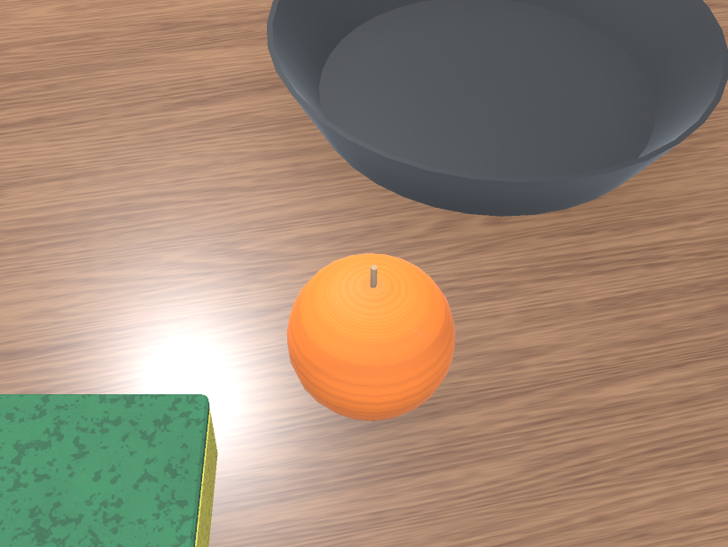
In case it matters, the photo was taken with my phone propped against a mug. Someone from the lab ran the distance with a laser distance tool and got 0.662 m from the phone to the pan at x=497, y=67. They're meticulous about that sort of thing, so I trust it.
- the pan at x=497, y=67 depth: 0.662 m
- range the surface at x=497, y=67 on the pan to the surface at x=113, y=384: 0.341 m
